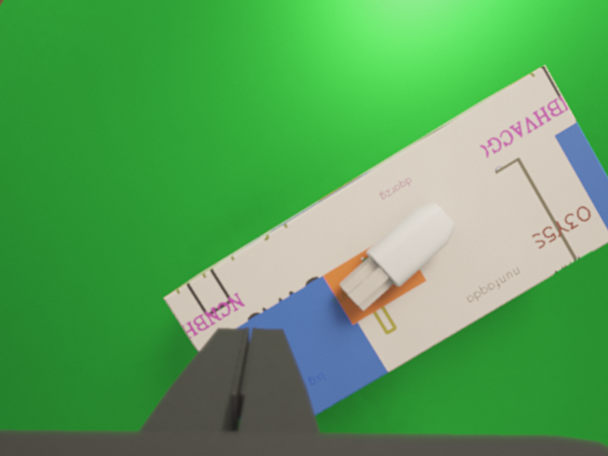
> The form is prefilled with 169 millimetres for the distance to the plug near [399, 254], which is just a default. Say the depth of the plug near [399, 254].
Its depth is about 142 millimetres.
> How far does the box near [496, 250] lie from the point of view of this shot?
156 millimetres or so.
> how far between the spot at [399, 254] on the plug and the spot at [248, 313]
61 millimetres or so.
